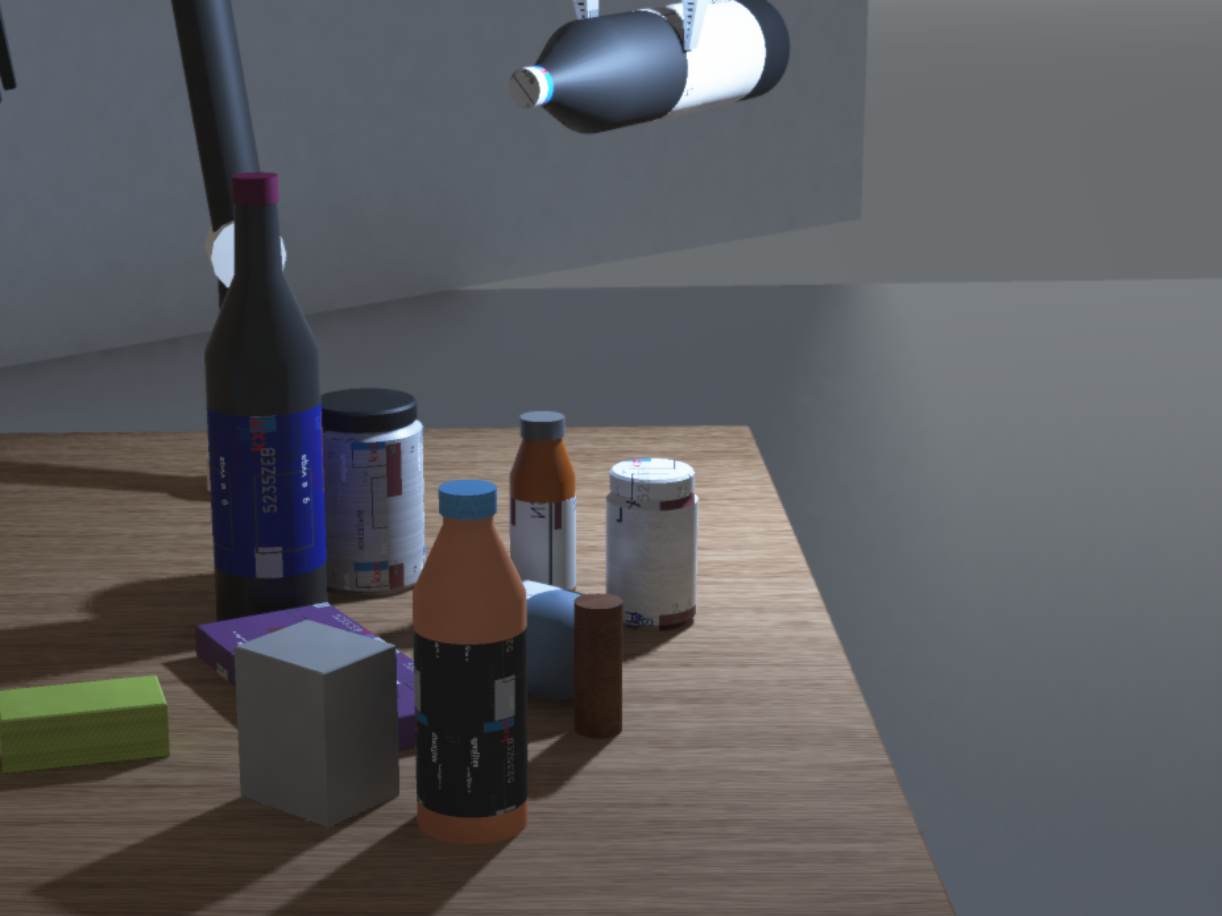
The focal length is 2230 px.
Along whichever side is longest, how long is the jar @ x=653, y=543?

113 mm

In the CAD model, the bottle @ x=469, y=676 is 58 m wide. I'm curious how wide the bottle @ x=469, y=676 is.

That 58 m doesn't fit this picture. I'd estimate 58 mm.

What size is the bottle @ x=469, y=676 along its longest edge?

191 mm

